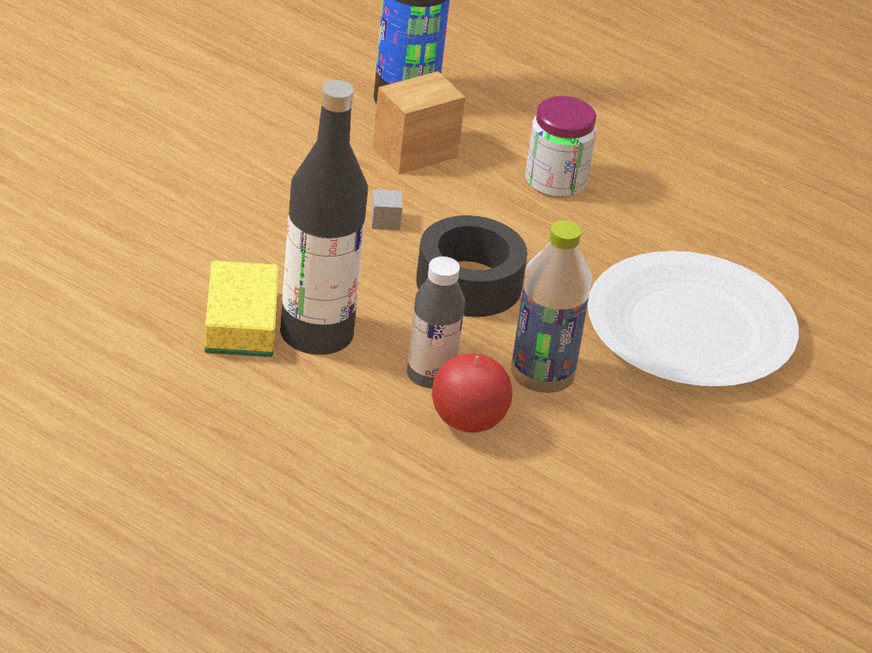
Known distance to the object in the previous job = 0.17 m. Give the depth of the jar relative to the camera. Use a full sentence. In camera coordinates, the jar has a depth of 2.7 m.
